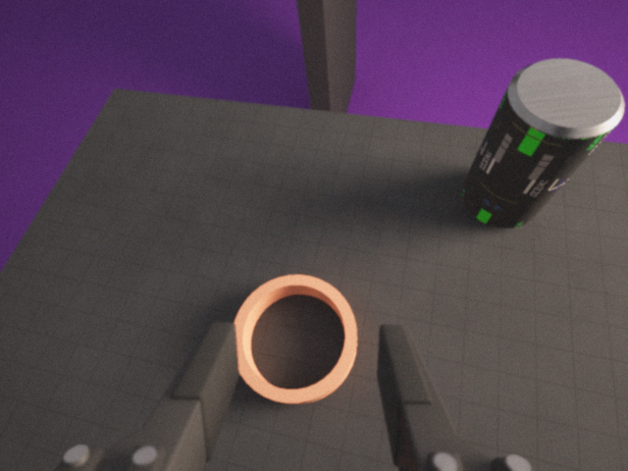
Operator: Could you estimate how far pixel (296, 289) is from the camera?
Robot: Close to 12 inches.
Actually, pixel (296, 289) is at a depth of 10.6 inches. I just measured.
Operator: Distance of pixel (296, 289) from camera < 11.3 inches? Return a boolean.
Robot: True
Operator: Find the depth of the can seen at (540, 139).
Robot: 7.9 inches from the camera.
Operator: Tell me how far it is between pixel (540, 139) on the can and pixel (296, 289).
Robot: 6.9 inches
